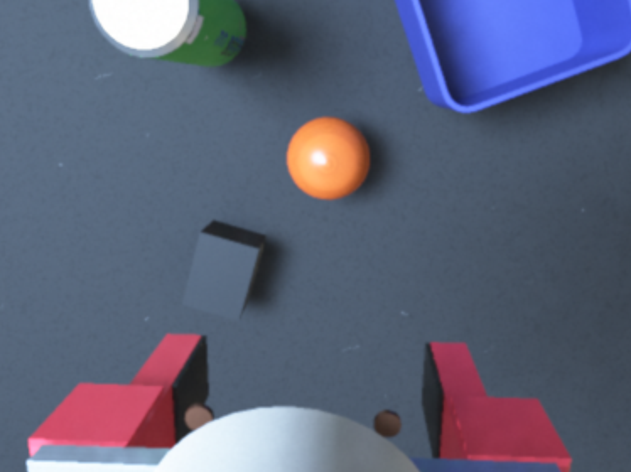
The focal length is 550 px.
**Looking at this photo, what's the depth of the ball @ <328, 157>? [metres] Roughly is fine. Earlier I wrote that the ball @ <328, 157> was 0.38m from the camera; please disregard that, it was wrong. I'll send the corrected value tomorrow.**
0.35m

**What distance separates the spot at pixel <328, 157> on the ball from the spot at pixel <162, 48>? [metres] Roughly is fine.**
0.13m

